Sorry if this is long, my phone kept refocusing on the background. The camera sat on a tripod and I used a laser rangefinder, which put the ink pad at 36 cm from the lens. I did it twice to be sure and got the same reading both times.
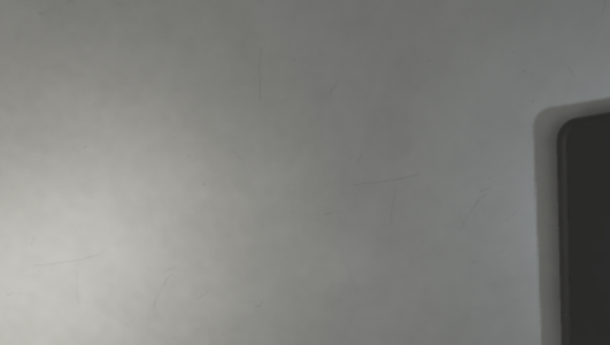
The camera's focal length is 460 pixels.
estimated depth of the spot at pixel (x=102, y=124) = 22.9 cm
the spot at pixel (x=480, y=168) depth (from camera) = 22.8 cm
